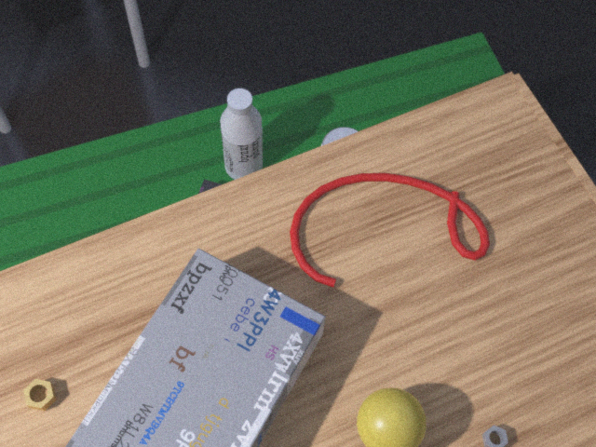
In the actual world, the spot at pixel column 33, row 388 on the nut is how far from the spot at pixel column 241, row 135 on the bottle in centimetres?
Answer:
58.4 centimetres
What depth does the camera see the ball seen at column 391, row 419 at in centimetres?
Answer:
46.7 centimetres
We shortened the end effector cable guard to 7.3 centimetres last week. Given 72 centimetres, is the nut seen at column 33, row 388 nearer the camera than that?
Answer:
yes
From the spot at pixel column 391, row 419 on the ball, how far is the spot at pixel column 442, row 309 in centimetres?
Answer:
9.7 centimetres
